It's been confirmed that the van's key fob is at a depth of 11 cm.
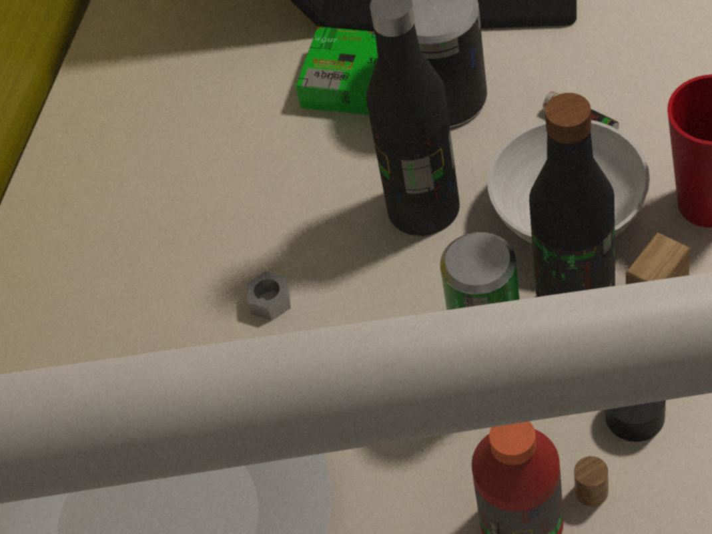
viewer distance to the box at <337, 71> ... 138.7 cm
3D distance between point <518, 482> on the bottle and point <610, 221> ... 20.4 cm
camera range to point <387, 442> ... 72.6 cm
